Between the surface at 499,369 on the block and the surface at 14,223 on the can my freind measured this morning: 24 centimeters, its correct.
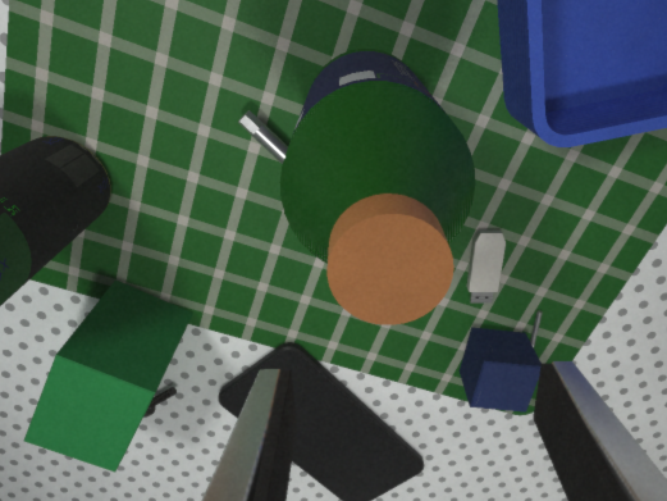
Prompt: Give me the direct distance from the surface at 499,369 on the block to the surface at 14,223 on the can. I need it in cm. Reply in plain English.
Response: 24 centimeters, going by the figure you gave.

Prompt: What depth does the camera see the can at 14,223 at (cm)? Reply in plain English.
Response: Depth: 19.9 centimeters.

